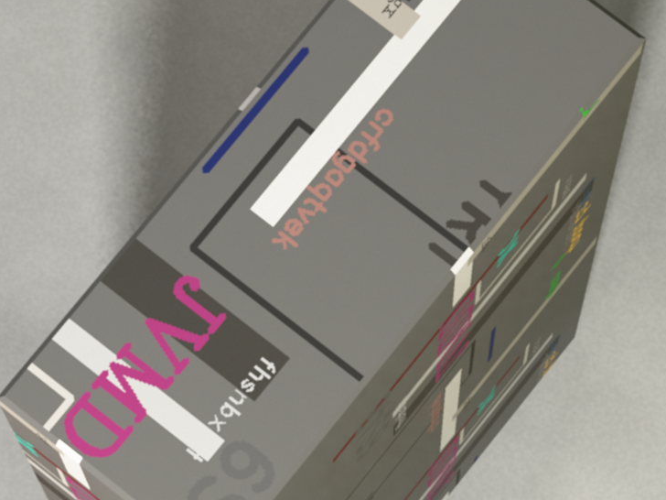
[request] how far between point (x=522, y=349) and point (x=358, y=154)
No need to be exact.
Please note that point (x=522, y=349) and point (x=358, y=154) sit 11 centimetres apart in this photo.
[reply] 11 centimetres
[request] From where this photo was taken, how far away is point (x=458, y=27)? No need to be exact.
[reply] 41 centimetres
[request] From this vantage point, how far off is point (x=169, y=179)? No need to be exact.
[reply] 57 centimetres
